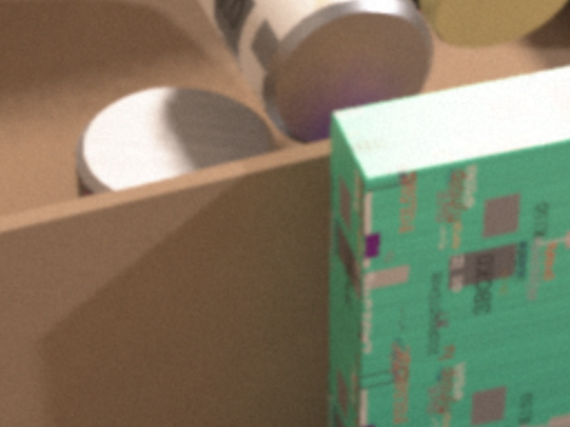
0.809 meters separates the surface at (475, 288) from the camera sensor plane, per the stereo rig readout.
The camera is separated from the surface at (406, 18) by 0.966 meters.
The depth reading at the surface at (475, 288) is 0.809 meters.
